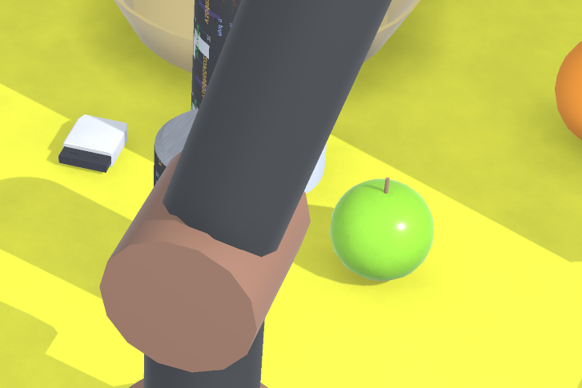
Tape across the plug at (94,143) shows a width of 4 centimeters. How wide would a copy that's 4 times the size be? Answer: 16 centimeters.
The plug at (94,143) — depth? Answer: 129 centimeters.
